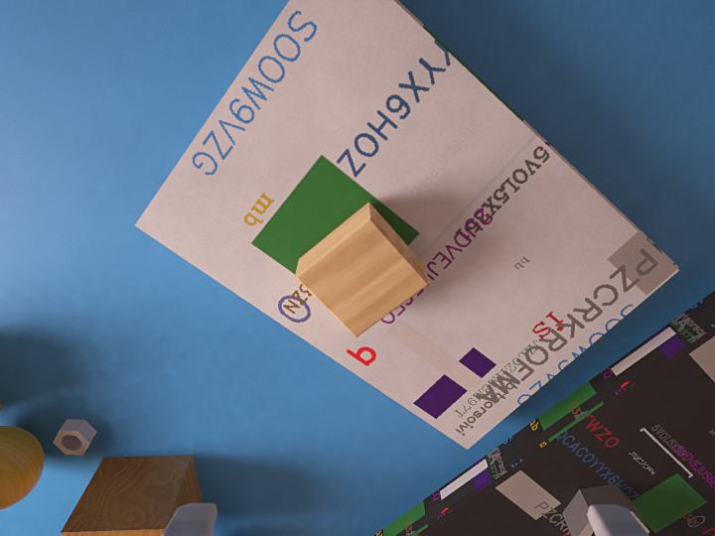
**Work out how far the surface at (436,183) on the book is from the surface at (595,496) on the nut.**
about 18.5 cm

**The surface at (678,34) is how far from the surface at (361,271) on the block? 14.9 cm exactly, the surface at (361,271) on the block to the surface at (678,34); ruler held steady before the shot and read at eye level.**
14.9 cm

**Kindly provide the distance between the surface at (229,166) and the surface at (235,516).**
about 21 cm

